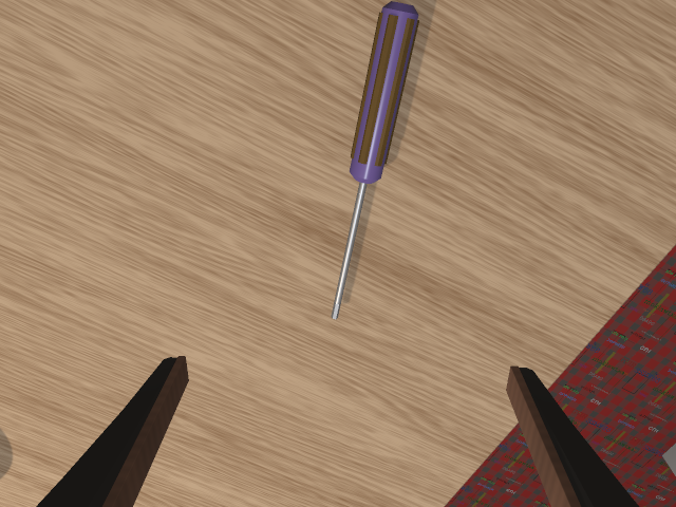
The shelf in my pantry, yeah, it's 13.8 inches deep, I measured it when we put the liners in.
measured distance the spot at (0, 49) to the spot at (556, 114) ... 10.2 inches
